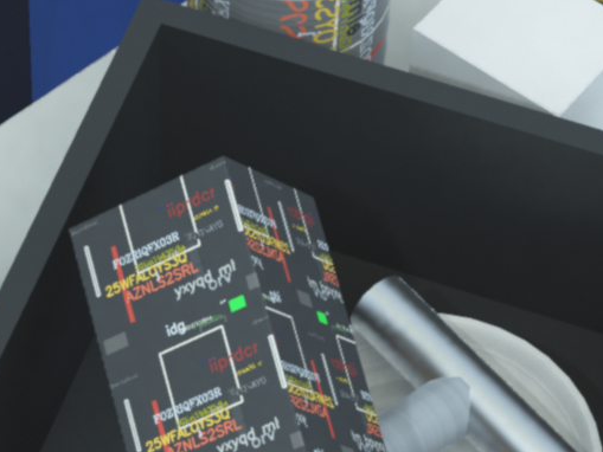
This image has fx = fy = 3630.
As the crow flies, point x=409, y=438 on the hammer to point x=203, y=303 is 0.13m.
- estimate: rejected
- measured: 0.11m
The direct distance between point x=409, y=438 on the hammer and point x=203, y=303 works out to 0.11m.
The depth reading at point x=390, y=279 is 1.17m.
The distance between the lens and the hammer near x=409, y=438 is 1.14m.
